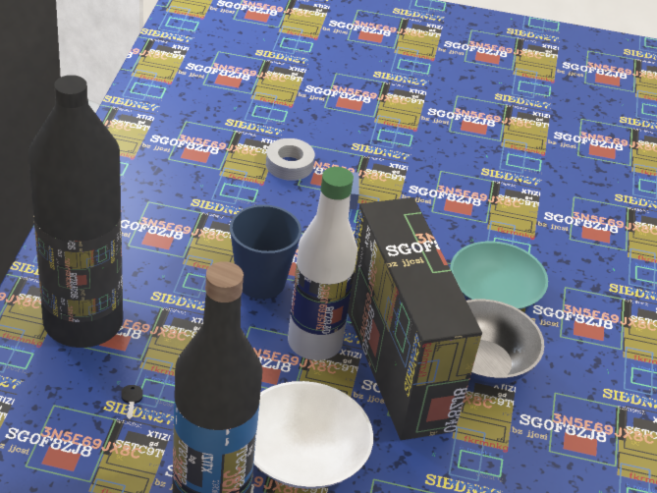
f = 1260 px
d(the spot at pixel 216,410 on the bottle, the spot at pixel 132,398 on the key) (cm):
24.8
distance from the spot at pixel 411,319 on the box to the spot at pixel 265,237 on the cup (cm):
28
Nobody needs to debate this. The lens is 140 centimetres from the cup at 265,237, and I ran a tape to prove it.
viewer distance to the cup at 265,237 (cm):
140
